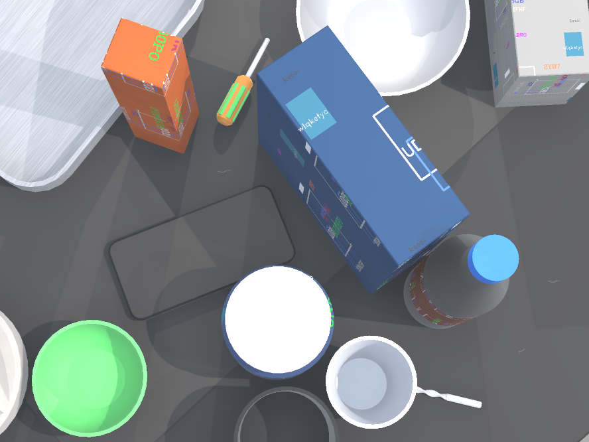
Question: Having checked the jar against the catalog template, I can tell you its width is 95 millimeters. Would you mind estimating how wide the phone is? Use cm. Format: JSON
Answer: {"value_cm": 8}

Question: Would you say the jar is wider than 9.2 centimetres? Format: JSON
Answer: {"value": true}

